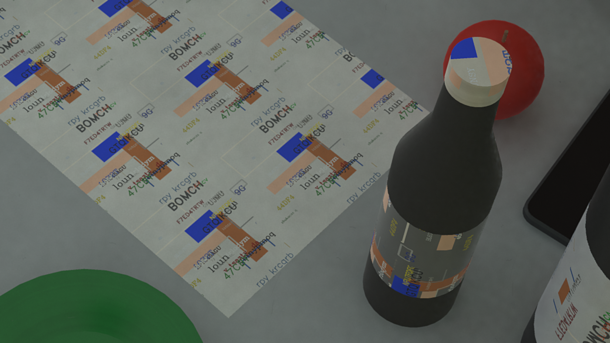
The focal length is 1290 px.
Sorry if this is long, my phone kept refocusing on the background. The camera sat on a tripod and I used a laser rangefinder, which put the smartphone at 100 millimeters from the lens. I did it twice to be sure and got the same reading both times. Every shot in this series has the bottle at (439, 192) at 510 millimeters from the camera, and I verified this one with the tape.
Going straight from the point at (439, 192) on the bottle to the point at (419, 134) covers 24 millimeters.
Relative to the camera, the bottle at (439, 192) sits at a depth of 510 millimeters.
